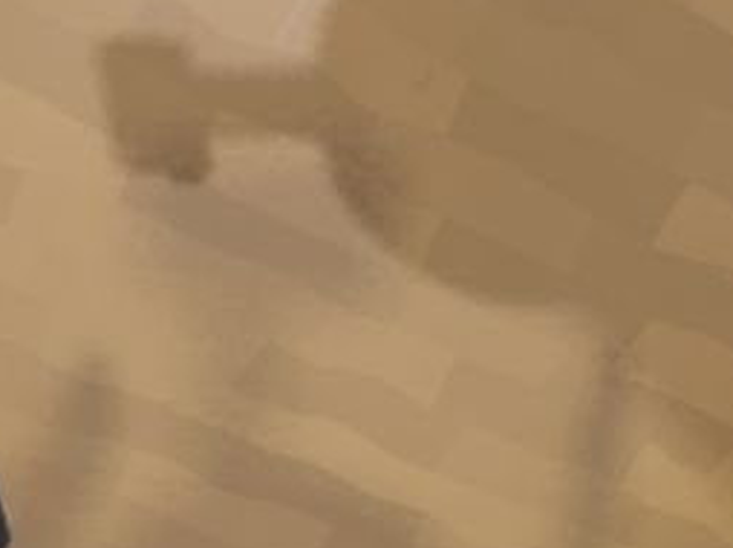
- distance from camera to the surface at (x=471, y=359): 218 mm
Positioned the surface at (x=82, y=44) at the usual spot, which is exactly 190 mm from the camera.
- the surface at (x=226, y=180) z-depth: 202 mm
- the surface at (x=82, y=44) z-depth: 190 mm
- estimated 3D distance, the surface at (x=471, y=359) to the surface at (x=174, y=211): 67 mm
